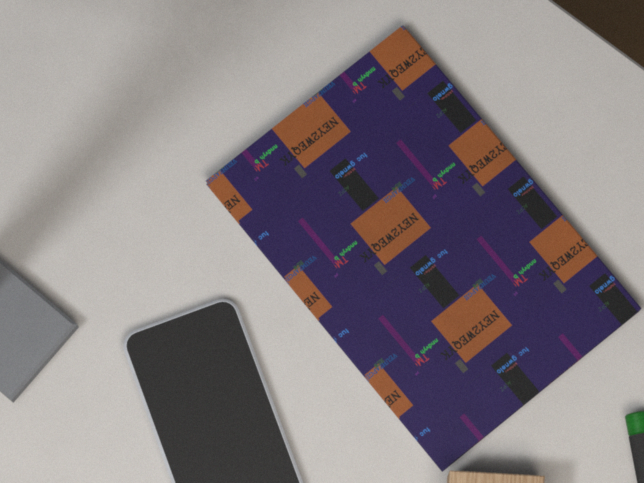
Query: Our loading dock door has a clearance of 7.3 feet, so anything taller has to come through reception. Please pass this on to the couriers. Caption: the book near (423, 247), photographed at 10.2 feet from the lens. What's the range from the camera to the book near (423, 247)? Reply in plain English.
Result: The answer is 10.2 feet.
